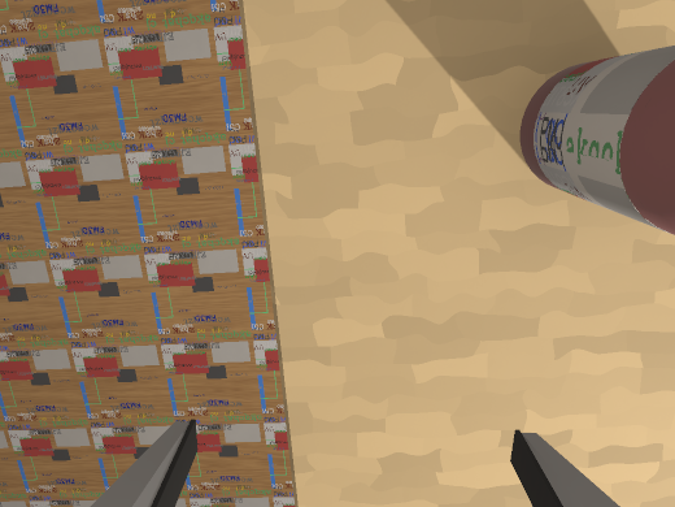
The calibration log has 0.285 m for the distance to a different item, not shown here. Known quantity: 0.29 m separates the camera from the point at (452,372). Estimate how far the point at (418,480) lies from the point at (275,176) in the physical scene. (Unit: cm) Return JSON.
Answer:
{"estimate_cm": 20.5}
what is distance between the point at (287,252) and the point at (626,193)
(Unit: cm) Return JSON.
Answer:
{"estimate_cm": 16.2}
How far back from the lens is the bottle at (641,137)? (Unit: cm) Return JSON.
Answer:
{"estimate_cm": 14.9}
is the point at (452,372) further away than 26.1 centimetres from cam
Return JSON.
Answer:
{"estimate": true}
